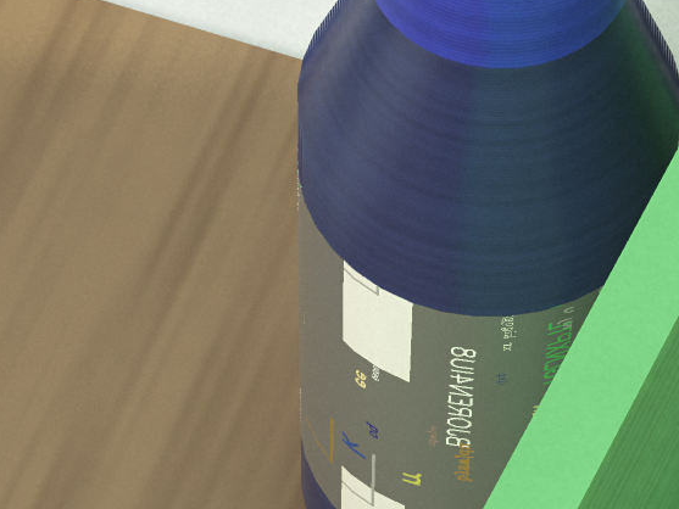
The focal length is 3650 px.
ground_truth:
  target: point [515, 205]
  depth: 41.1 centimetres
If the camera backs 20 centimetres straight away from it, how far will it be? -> 61.1 centimetres
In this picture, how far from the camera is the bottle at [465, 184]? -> 41 centimetres
